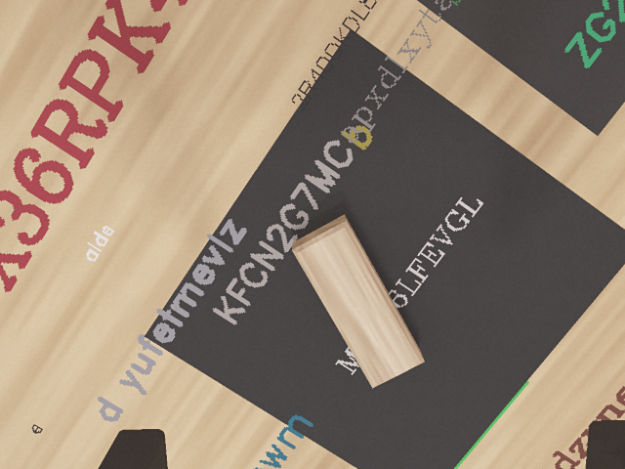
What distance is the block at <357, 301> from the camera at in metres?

0.188

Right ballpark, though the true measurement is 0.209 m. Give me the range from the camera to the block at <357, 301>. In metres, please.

0.209

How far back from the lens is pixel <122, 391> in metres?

0.23

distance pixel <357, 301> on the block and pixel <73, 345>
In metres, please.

0.105

